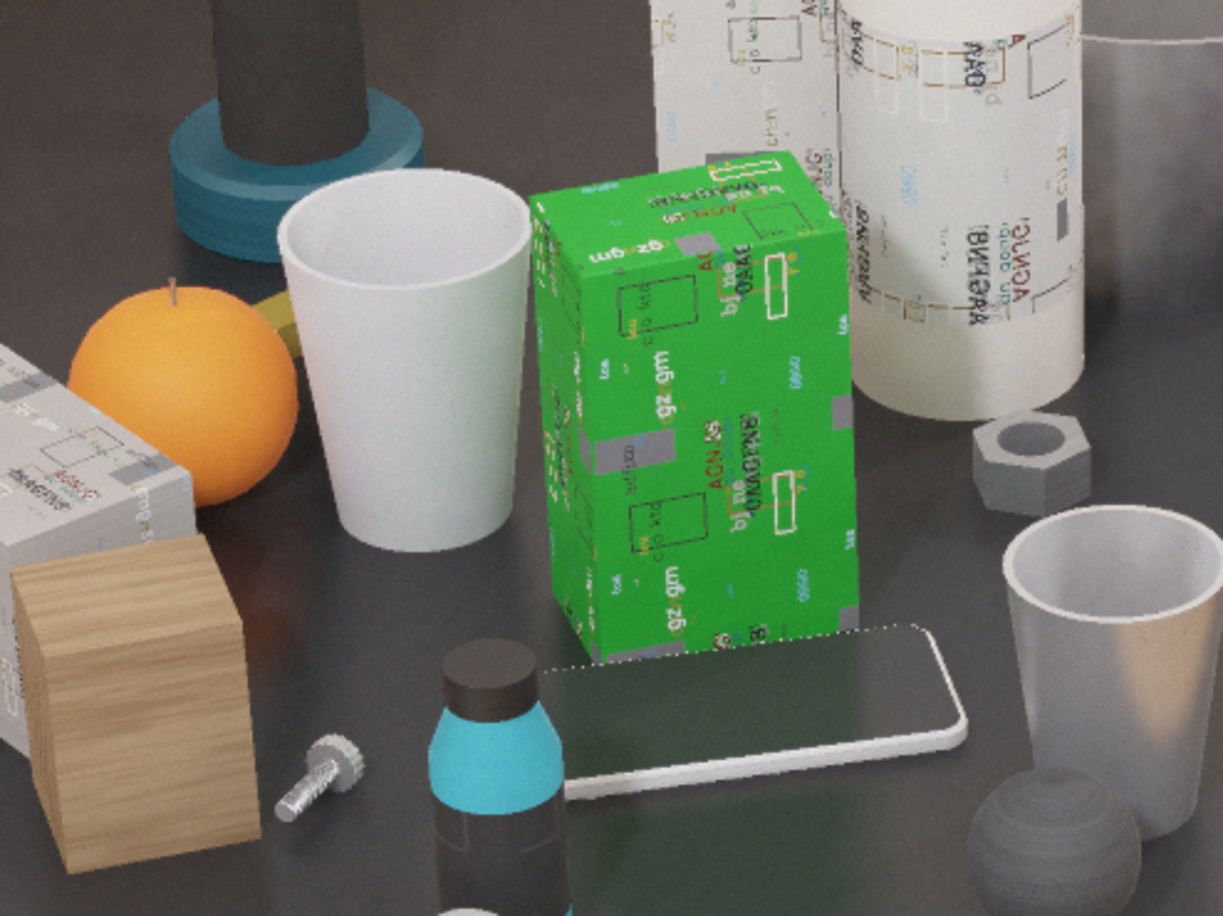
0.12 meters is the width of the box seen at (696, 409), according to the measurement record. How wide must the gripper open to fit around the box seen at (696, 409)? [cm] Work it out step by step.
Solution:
Real size = 12.0 cm, as given
So the width is 12.0 cm.
